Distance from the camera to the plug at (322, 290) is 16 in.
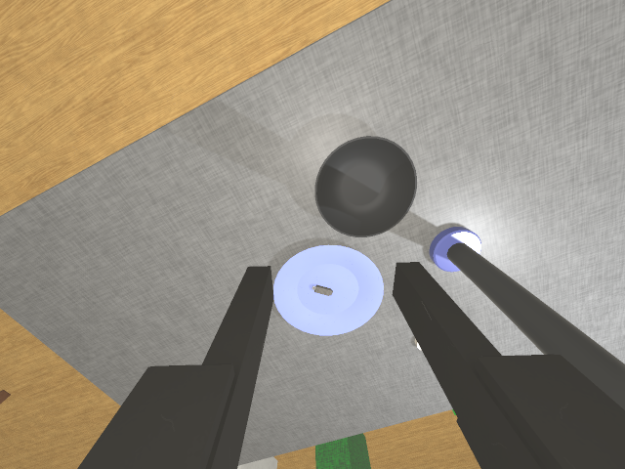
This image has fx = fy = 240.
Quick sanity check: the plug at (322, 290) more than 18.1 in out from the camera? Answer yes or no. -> No.
